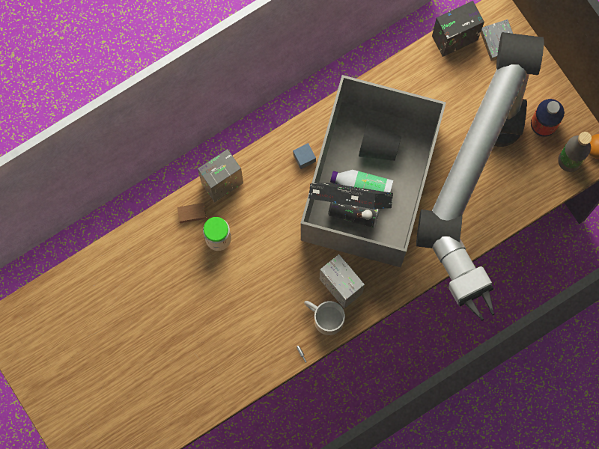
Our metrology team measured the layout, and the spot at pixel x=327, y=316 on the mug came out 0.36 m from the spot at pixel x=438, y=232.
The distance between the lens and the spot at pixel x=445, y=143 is 3.83 m.
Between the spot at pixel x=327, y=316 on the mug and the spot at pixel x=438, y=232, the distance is 0.36 m.
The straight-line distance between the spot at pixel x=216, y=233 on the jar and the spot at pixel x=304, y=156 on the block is 0.29 m.
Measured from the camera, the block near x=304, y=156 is 3.78 m away.
